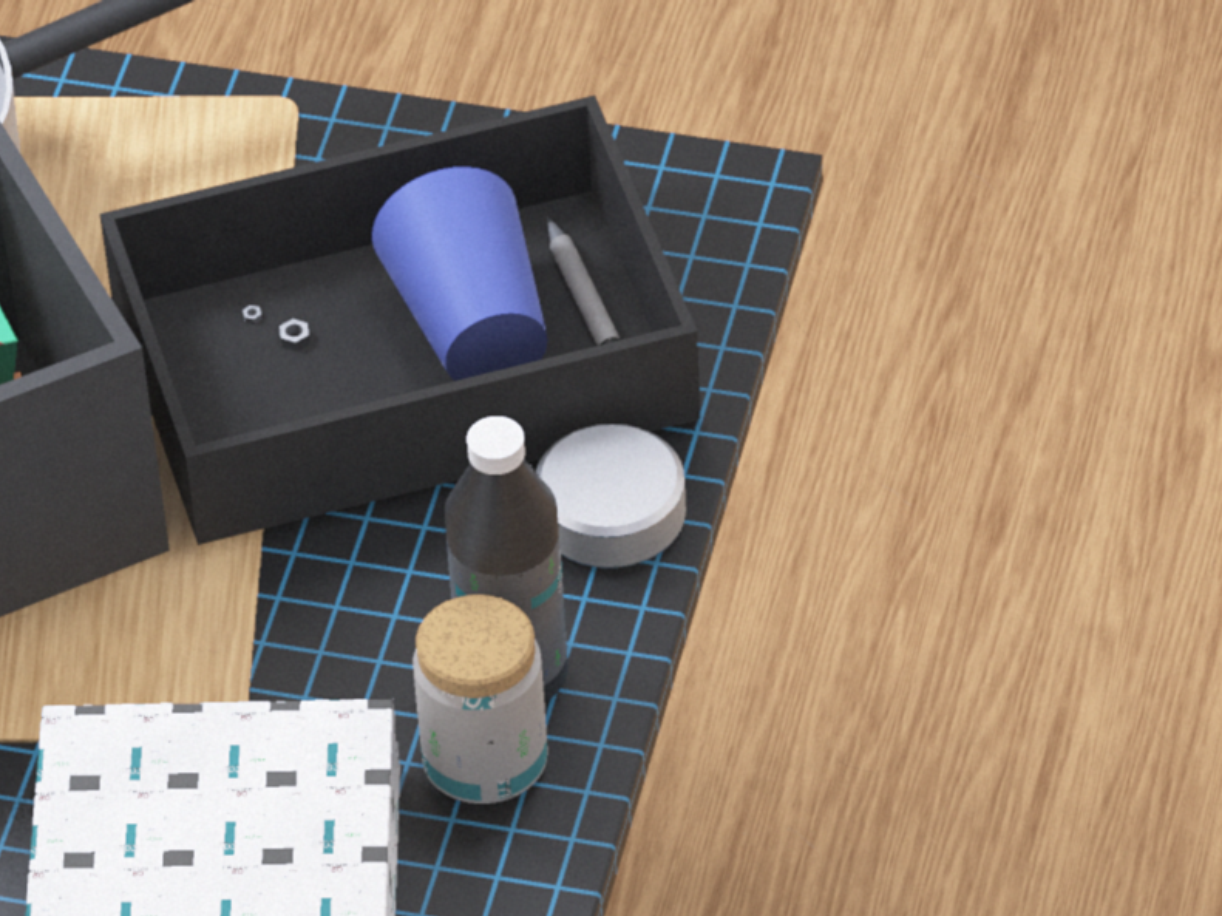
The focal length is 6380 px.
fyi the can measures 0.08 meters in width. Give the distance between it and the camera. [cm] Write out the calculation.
Actual span ≈ 8.0 cm (given)
Endpoints: (558, 511), (684, 473)
Apparent span = √((684 - 558)² + (511 - 473)²) = 132 px
Distance from the camera = focal length · actual span / apparent span = 6380 · 8.0 / 132 = 386.7 cm
